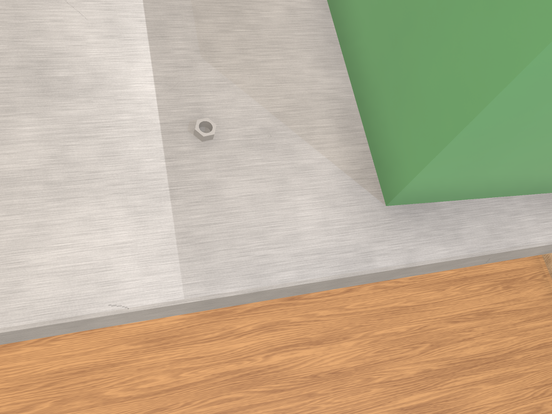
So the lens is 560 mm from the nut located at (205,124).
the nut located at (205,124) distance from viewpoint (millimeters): 560
